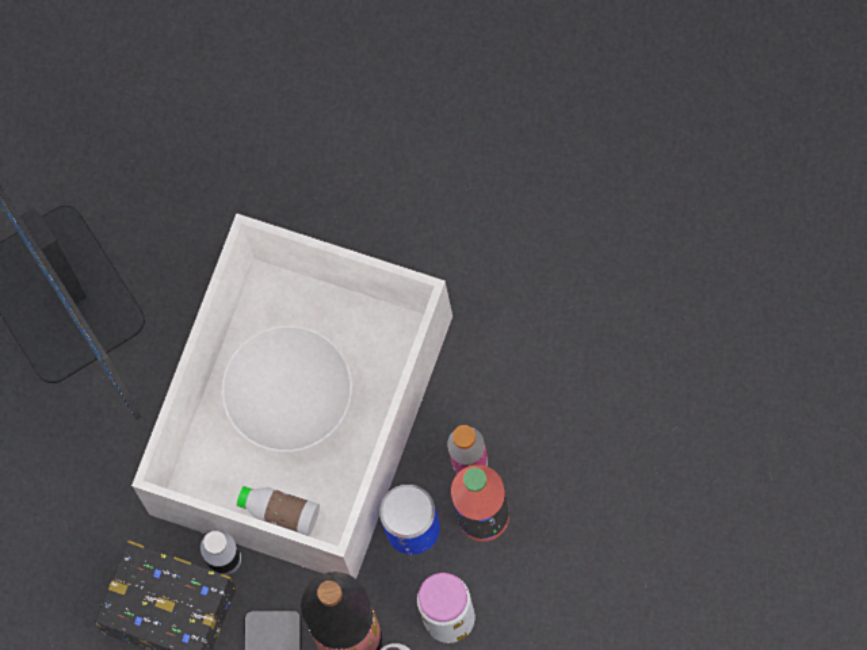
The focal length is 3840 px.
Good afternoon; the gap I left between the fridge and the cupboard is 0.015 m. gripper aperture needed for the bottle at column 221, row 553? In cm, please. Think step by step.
Depth: about 517.2 cm
Endpoints: (205, 560), (237, 544)
Apparent size = sqrt((237 - 205)^2 + (560 - 544)^2) = 36 px
Actual size = depth * apparent size / focal length = 517.2 * 36 / 3840 = 4.8 cm
